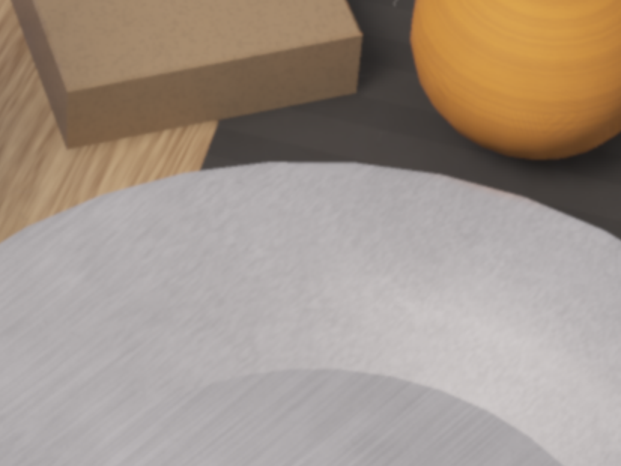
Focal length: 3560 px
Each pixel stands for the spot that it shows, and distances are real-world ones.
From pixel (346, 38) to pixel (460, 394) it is 109 mm.
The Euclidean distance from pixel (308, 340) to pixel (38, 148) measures 98 mm.
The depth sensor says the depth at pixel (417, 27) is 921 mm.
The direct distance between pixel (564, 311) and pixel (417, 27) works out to 87 mm.
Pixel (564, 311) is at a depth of 888 mm.
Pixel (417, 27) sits 921 mm from the camera.
